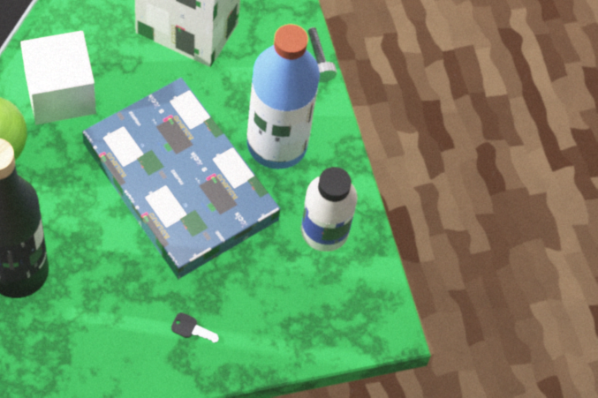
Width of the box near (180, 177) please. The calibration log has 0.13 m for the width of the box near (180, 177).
0.13 m
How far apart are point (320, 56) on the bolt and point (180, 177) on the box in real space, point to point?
around 0.22 m
